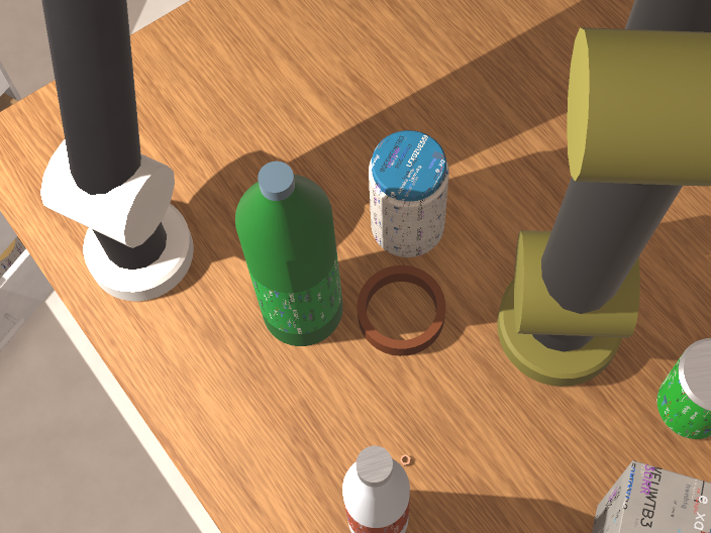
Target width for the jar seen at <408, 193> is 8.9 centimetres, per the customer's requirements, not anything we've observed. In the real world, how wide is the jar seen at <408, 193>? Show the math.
Depth ≈ 114.7 cm
Opposite edges: (370, 193), (446, 193)
Size in pixels = 446 - 370 = 76 px
Focal length ≈ 1130 px
True size = depth * size in pixels / focal length = 114.7 * 76 / 1130 = 7.7 cm
